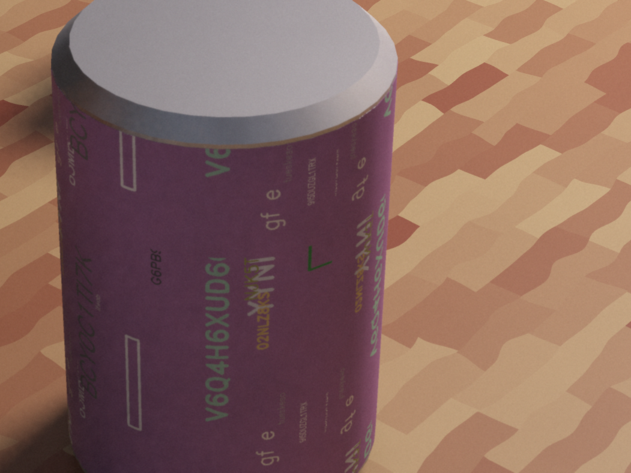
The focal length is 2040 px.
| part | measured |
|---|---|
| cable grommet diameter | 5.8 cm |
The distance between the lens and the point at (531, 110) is 62.8 cm.
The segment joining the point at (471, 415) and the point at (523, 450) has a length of 1.7 cm.
